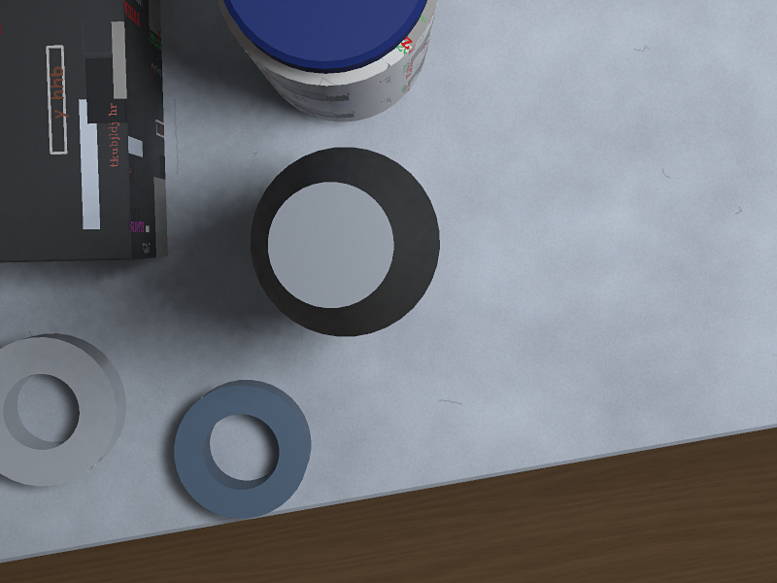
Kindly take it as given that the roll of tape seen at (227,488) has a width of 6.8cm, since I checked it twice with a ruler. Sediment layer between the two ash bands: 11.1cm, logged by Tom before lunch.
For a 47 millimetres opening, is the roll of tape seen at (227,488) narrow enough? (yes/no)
no
